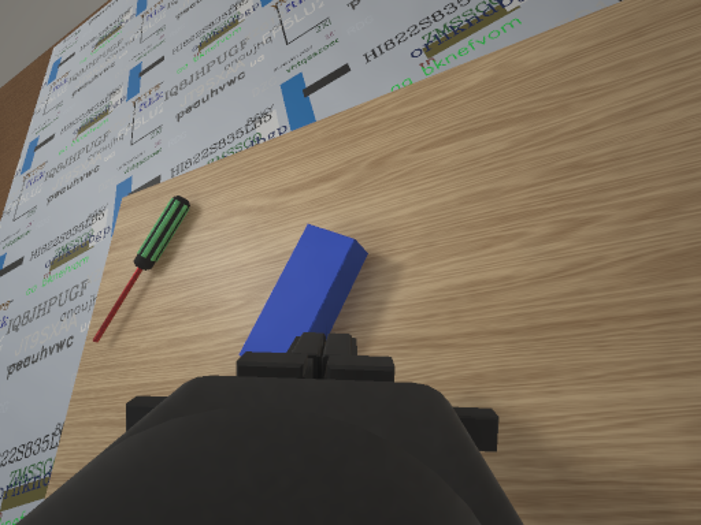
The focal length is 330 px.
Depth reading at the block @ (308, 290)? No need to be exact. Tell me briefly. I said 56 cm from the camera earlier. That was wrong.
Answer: Looks like 19 cm.
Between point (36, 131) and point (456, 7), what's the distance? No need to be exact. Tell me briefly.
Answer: I'd say 63 cm.
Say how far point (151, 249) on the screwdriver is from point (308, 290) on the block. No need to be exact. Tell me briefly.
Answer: roughly 17 cm
